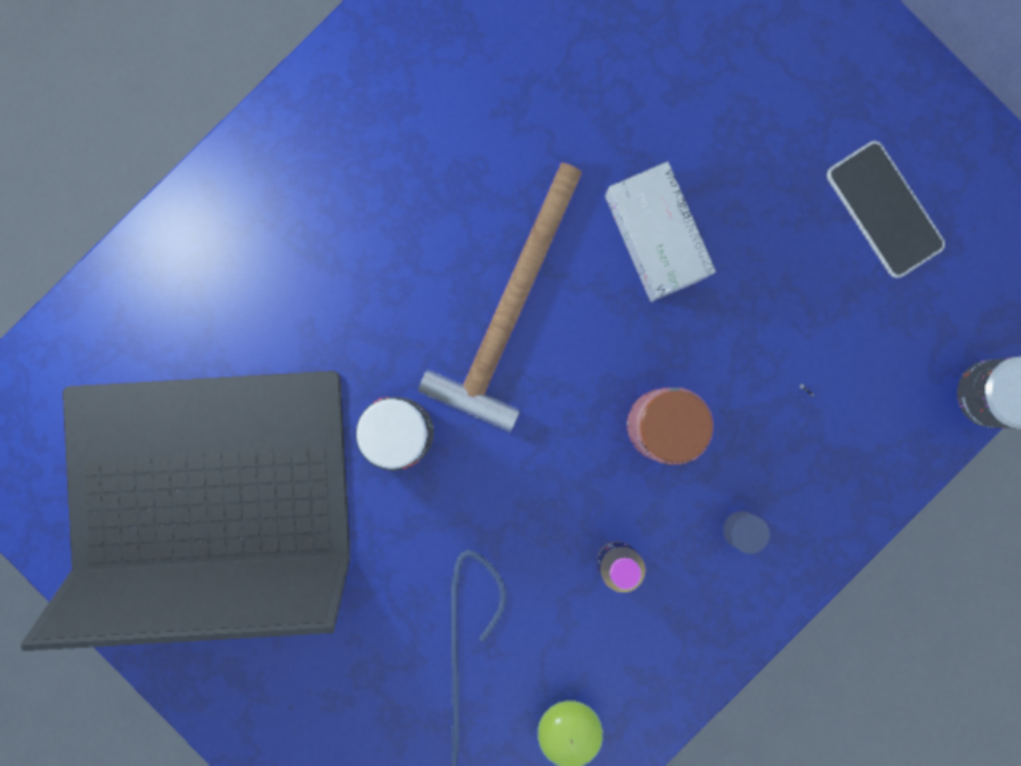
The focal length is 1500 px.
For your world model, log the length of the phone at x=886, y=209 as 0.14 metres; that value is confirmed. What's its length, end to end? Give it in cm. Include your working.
Actual size = 14.0 cm (given)
Answer: 14.0 cm
